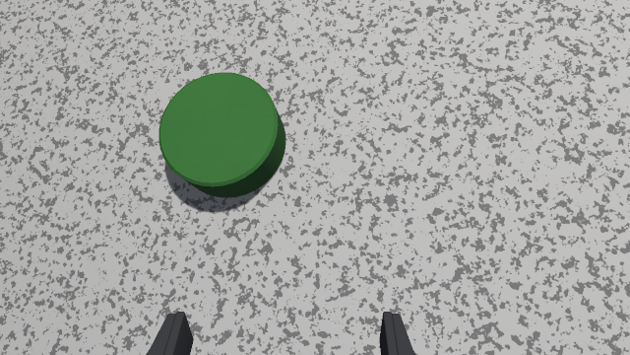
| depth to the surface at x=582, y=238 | 165 millimeters |
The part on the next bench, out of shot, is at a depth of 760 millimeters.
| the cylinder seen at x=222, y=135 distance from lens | 170 millimeters |
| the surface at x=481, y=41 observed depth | 191 millimeters |
